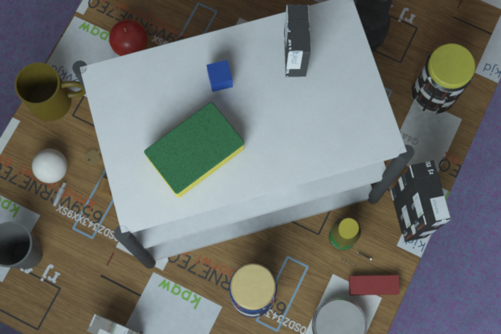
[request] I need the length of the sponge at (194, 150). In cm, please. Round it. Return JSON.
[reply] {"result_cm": 11}
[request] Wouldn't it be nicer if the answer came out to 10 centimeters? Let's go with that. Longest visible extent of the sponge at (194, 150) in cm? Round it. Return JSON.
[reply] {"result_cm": 11}
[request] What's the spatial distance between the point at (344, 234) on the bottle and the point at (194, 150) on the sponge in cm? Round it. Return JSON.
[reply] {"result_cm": 32}
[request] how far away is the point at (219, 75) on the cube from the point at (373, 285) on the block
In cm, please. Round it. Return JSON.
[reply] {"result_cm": 45}
